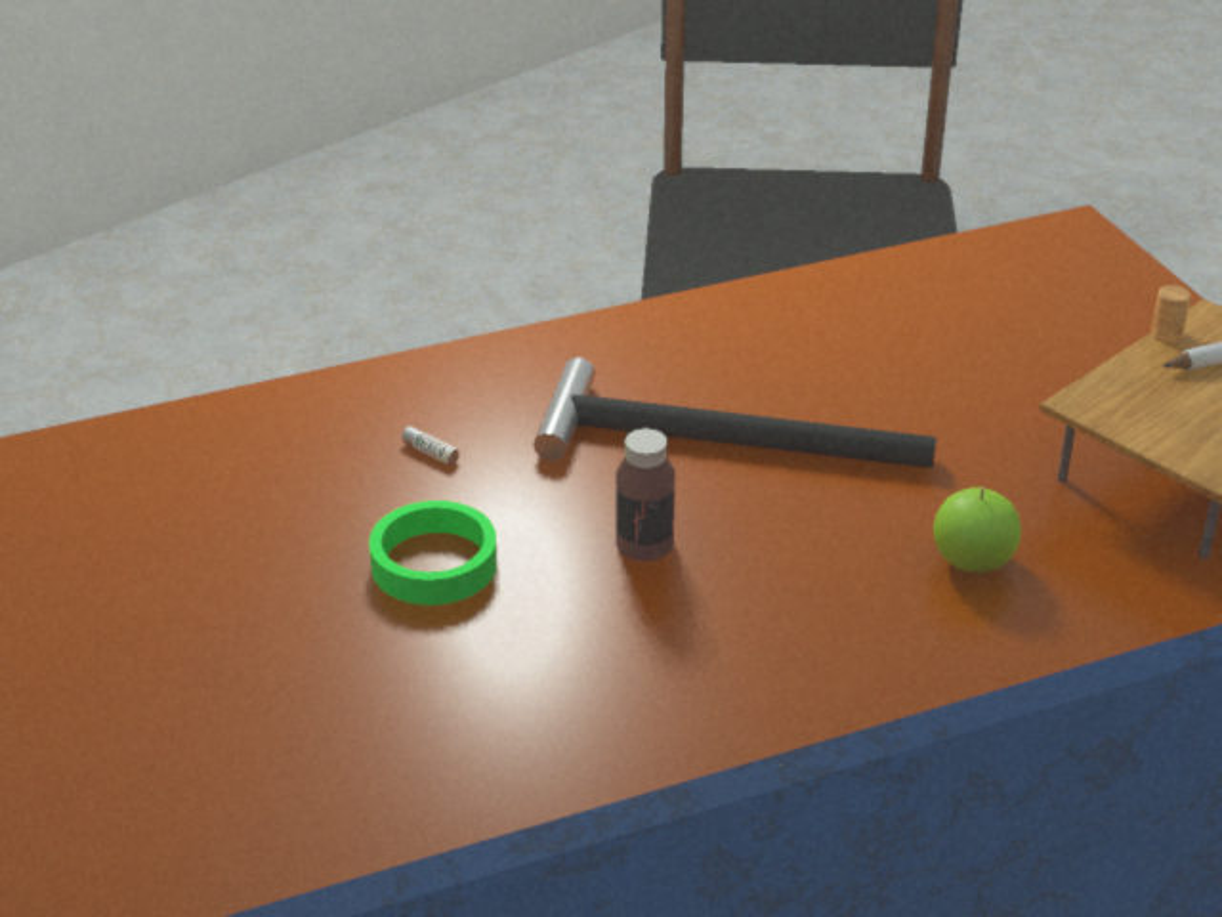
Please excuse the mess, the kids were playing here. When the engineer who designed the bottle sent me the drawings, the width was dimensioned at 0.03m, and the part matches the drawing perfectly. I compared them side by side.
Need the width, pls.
0.03m.

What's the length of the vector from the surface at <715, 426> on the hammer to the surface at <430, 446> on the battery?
0.16m.

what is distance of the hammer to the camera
1.15m.

